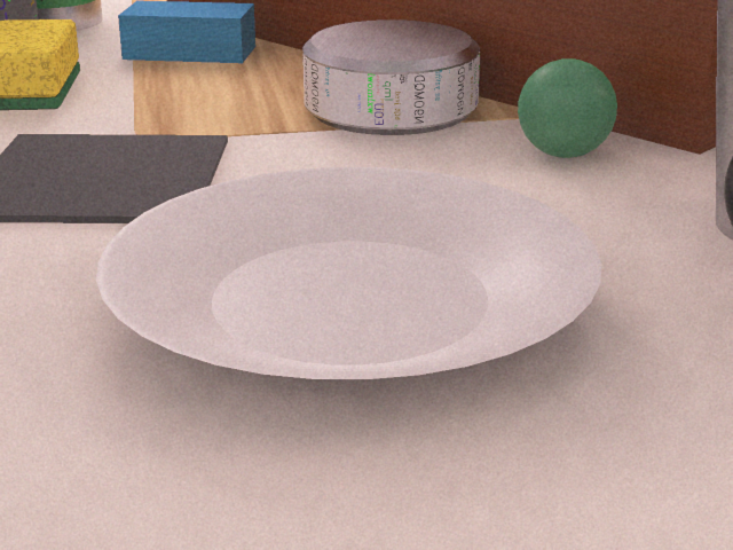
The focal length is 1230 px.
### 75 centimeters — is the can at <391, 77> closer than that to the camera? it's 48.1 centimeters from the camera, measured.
yes

